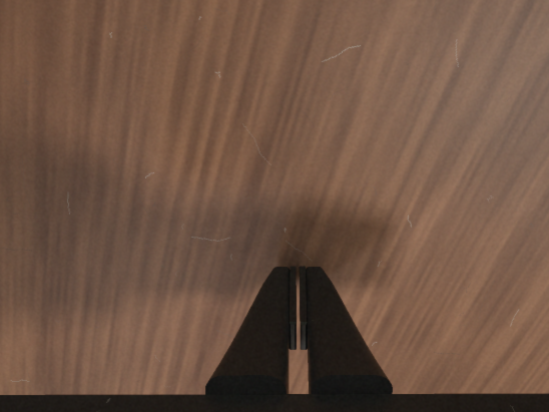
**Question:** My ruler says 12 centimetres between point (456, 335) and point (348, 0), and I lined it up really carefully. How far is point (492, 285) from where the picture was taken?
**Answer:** roughly 14.6 centimetres

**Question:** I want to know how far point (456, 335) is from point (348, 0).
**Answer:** 12 centimetres

